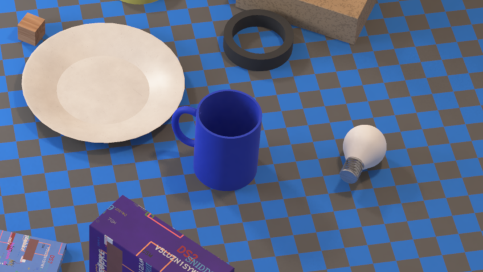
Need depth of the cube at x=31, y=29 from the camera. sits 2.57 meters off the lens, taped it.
2.57 meters.

